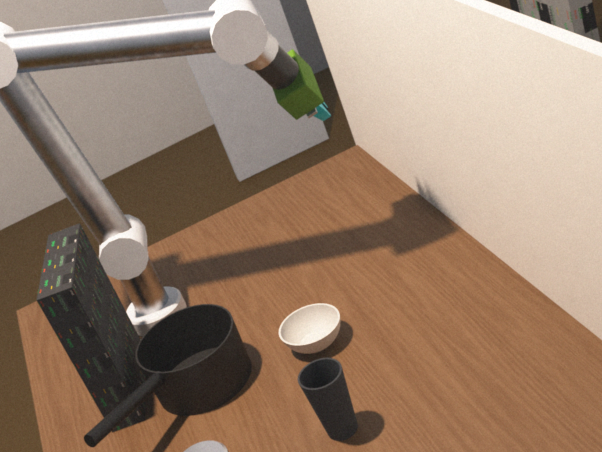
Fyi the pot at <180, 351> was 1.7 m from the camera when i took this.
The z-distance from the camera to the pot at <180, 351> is 1.7 m.
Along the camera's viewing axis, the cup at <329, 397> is 1.37 m out.
